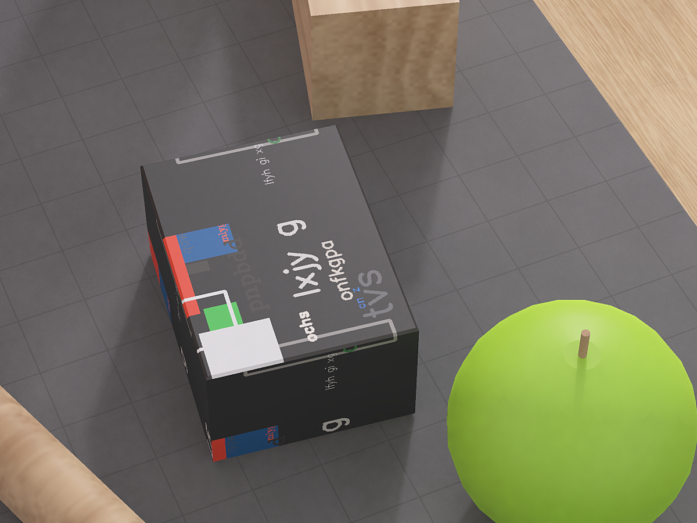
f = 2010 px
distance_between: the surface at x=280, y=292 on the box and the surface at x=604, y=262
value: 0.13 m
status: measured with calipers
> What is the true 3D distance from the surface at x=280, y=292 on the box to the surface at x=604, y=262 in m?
0.13 m.
